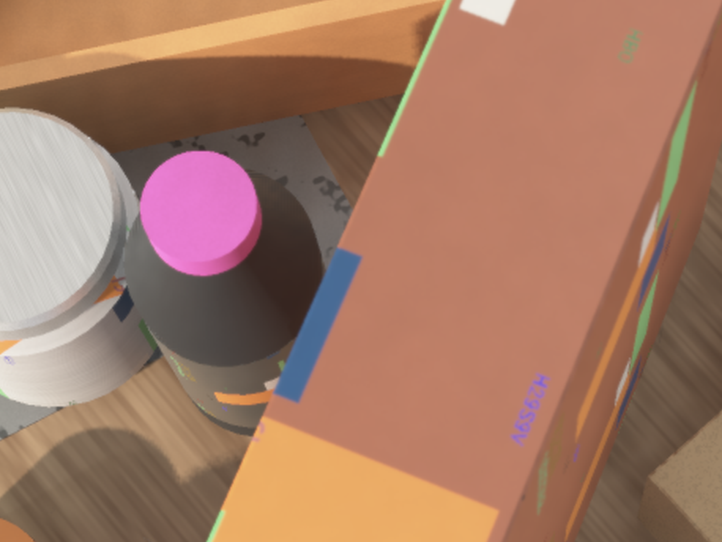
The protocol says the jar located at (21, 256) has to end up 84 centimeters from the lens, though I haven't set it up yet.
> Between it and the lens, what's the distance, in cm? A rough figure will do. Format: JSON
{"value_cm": 71}
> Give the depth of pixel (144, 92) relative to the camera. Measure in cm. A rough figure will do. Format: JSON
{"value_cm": 77}
